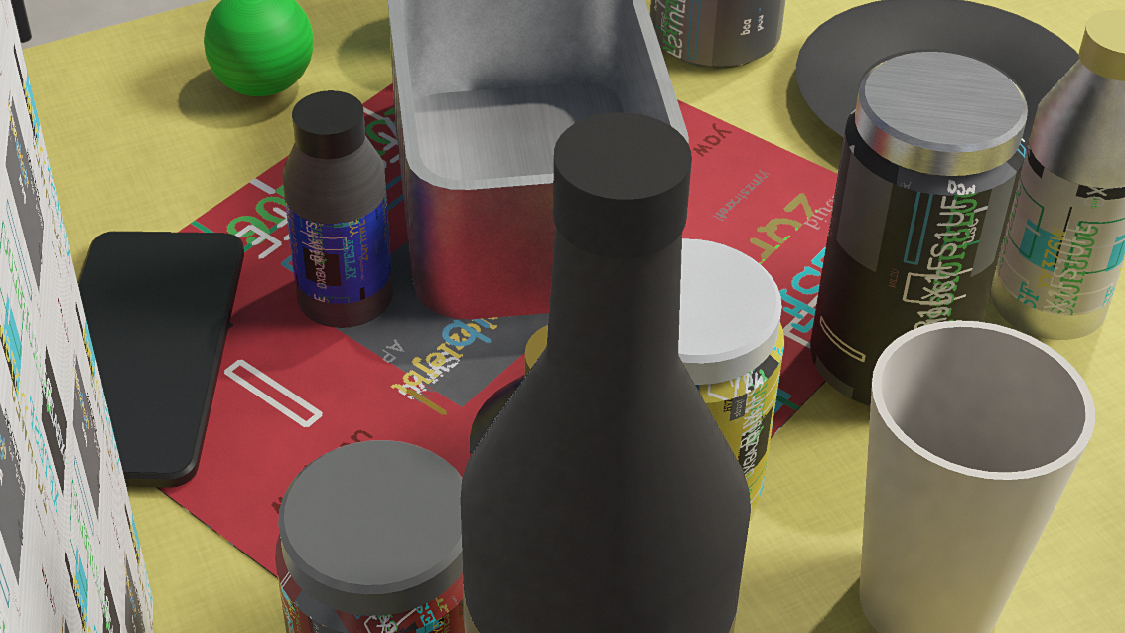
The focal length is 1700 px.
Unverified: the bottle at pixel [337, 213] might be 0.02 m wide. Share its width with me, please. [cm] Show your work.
Distance from the camera ≈ 72.3 cm
Endpoints: (287, 214), (387, 203)
Span in the image = √((387 − 287)² + (214 − 203)²) = 101 px
True span = distance from the camera × span in the image / focal length = 72.3 × 101 / 1700 = 4.3 cm
